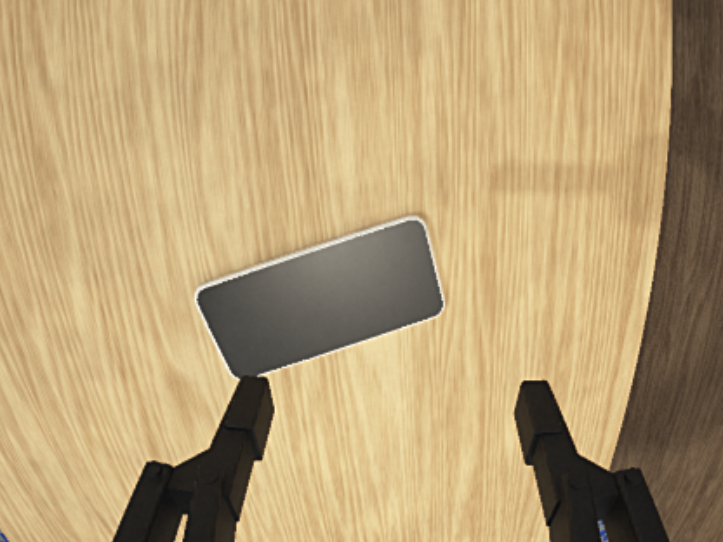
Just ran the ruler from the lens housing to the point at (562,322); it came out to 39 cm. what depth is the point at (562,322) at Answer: 39 cm
